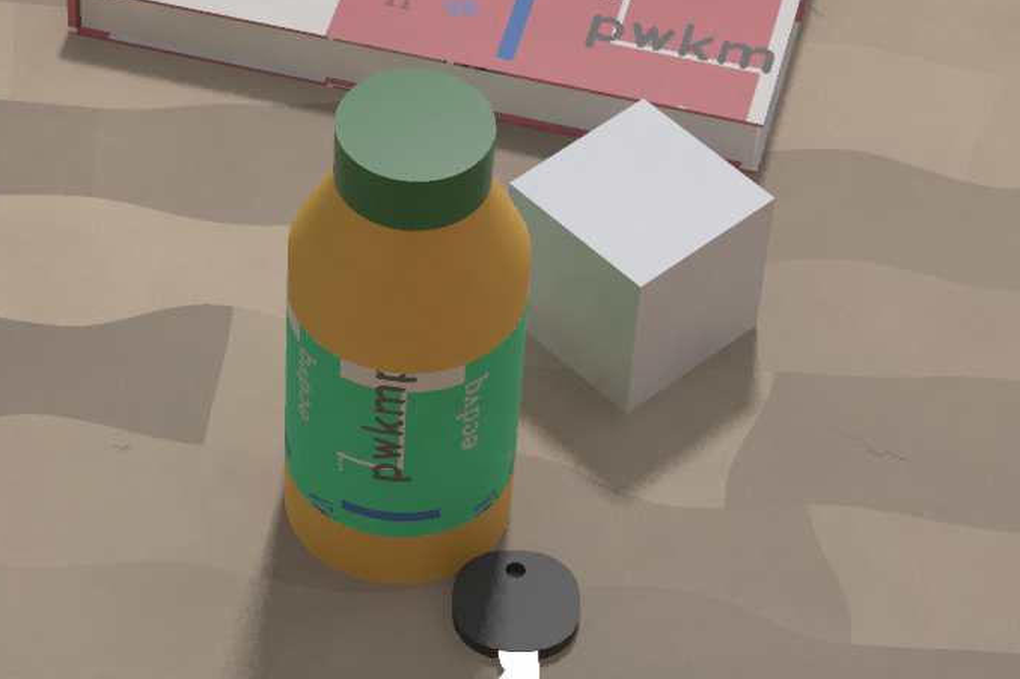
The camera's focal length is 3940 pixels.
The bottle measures 2 in across.
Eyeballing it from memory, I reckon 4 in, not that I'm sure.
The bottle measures 2 in across.
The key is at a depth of 31 in.
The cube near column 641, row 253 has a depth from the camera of 32 in.
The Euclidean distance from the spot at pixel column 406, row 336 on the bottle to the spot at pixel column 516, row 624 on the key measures 3 in.
